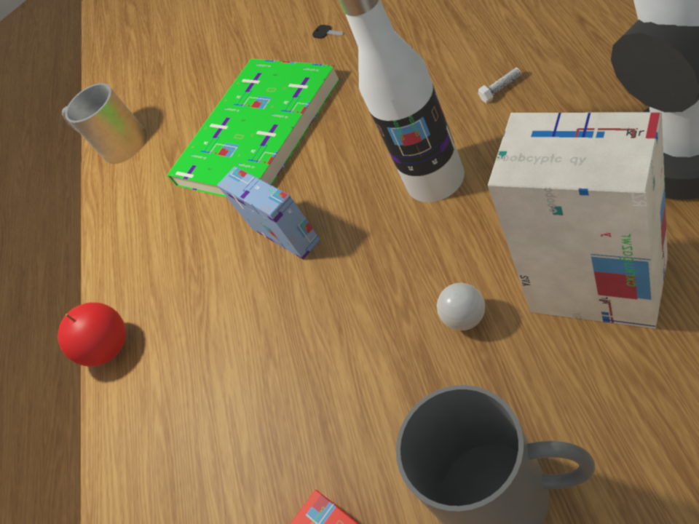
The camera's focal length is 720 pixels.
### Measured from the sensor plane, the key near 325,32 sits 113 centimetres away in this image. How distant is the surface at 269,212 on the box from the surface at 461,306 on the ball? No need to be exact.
25 centimetres

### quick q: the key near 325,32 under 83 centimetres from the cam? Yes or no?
No

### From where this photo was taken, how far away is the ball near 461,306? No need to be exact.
71 centimetres

